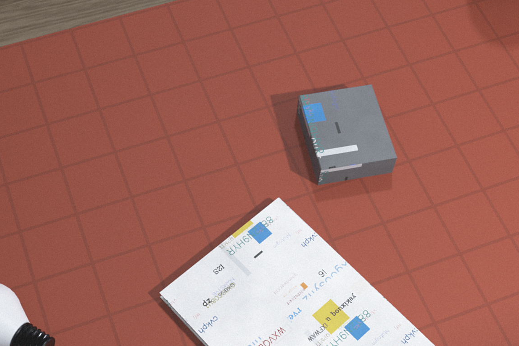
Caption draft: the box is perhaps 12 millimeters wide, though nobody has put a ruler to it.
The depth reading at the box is 842 millimeters.
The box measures 76 millimeters across.
